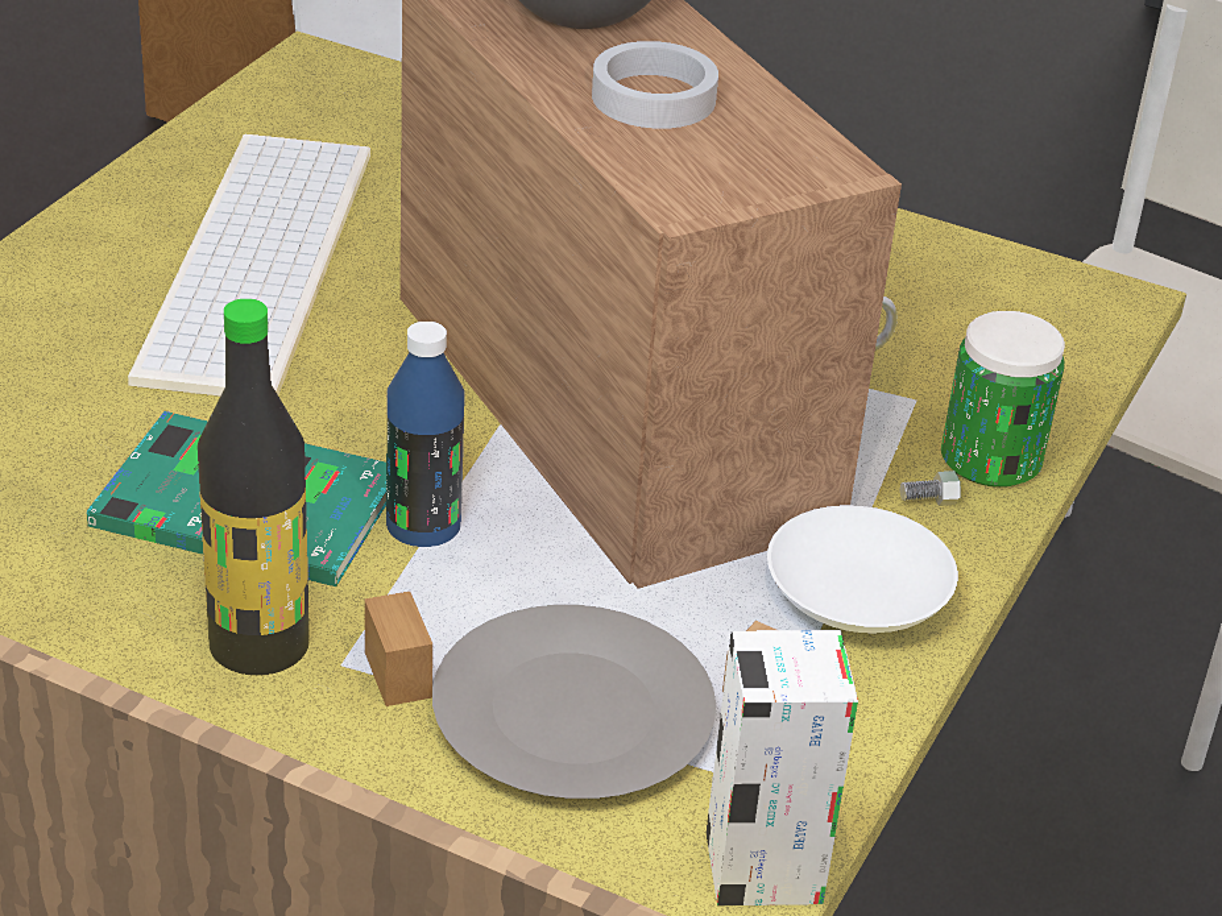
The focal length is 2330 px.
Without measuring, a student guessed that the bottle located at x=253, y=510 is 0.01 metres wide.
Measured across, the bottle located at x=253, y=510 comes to 0.07 metres.
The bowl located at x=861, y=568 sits 1.87 metres from the camera.
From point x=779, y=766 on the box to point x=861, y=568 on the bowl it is 0.4 metres.
